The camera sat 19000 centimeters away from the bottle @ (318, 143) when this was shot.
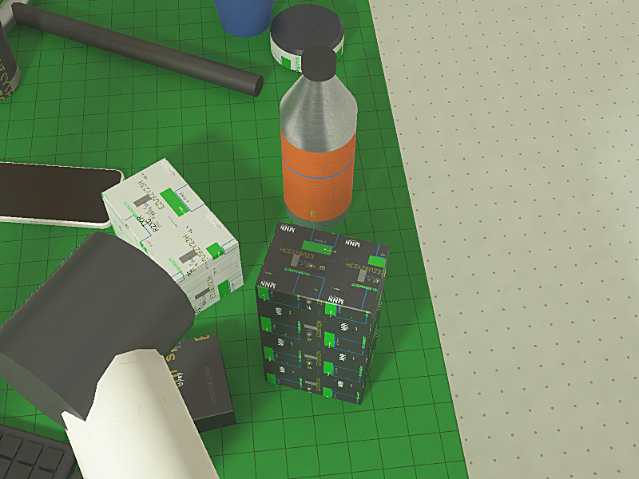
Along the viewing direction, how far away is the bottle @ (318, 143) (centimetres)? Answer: About 75.4 centimeters, going by the photo. Is 19000 centimeters a typo?
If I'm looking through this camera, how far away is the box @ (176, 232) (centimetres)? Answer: About 77 centimeters
